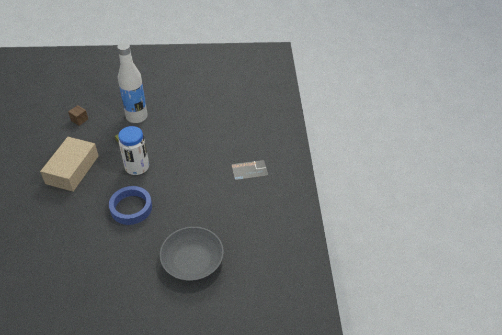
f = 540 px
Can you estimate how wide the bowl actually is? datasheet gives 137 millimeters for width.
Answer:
137 millimeters
